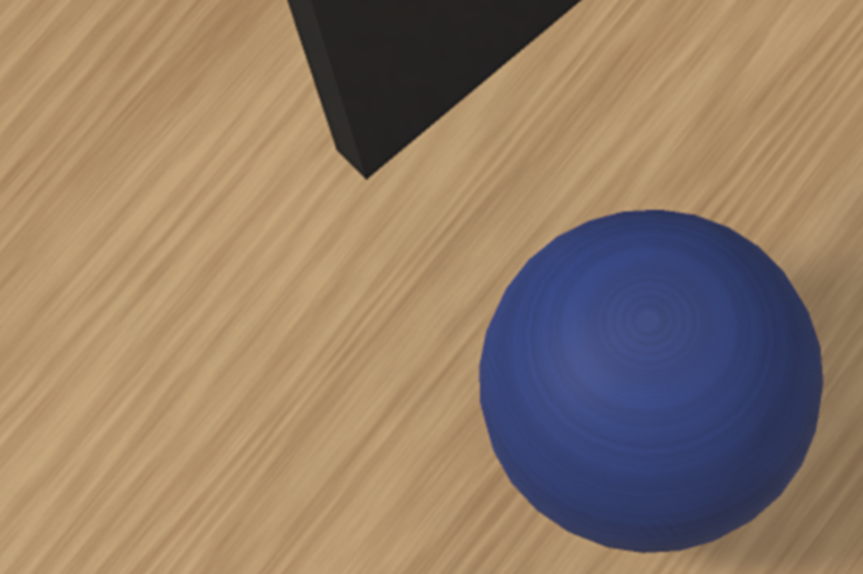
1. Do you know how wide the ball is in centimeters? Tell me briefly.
roughly 6.4 centimeters
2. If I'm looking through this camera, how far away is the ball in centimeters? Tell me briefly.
41.8 centimeters from the camera.
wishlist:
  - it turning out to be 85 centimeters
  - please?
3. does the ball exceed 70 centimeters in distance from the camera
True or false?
False
